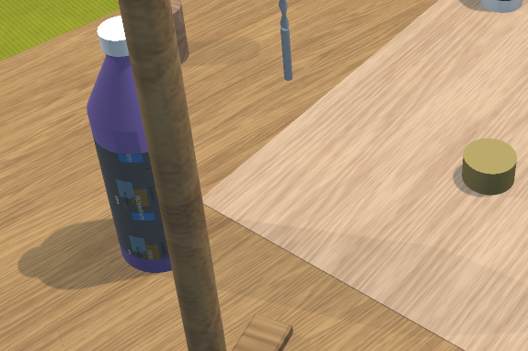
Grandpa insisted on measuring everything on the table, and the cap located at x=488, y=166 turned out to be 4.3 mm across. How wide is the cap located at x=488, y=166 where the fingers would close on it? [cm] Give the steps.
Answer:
4.3 mm can't be right, so I'll go by the picture.
Depth ≈ 78.0 cm
Edge pixels: (463, 166), (515, 166)
Size in the image = 515 - 463 = 52 px
Focal length ≈ 940 px
Real size = depth * size in the image / focal length = 78.0 * 52 / 940 = 4.3 cm
